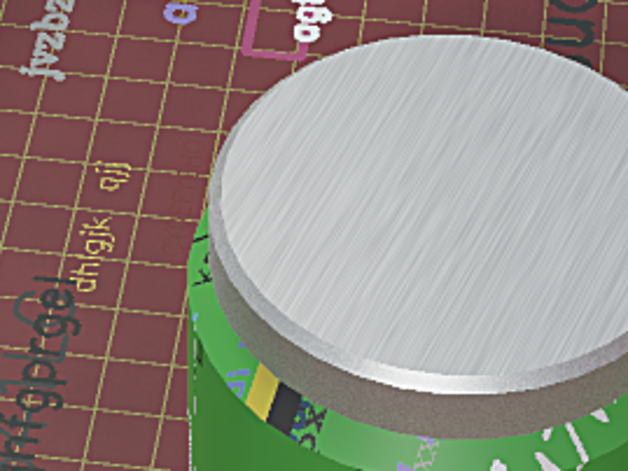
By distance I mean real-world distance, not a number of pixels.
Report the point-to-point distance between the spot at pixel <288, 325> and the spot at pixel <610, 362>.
2 inches.
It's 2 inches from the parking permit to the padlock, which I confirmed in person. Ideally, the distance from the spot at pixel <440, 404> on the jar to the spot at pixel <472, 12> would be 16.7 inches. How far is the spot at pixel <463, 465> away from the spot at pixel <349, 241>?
1.6 inches.
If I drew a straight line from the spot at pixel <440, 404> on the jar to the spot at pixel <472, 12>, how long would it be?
9.3 inches.
